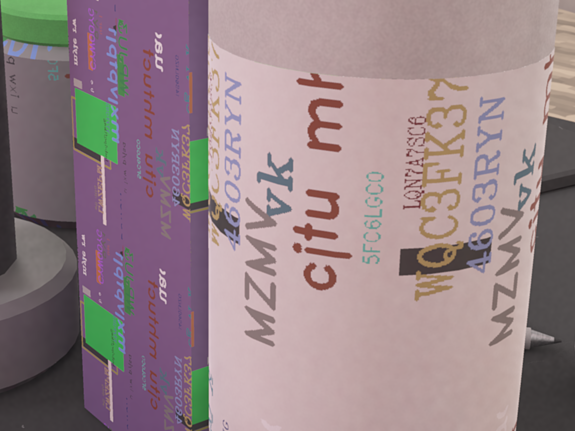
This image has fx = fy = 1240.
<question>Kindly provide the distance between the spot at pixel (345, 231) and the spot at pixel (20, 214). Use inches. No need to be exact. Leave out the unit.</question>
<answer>13</answer>
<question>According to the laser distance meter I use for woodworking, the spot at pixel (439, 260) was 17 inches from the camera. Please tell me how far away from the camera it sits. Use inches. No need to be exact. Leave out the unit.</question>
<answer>17</answer>
